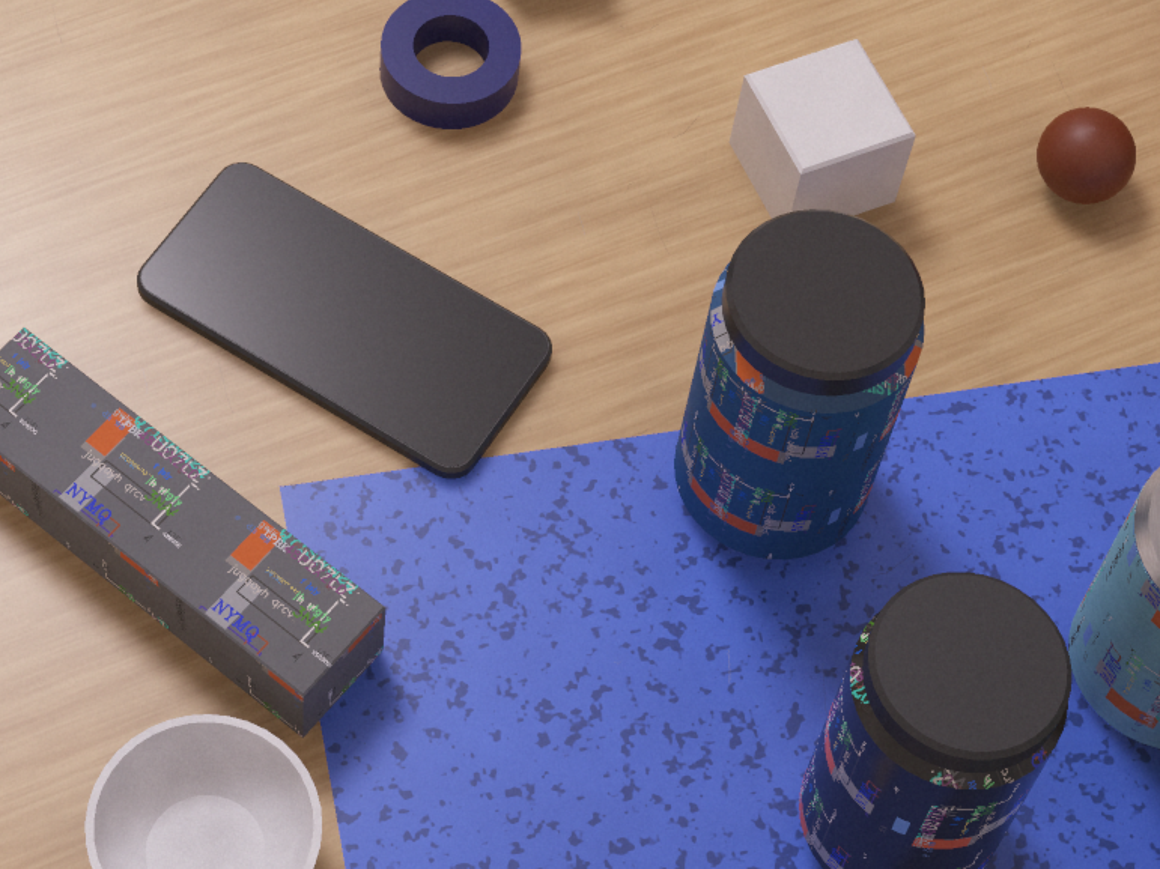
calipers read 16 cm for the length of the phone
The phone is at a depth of 118 cm.
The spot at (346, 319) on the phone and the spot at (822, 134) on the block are 21 cm apart.
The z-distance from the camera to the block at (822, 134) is 118 cm.
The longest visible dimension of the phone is 16 cm.
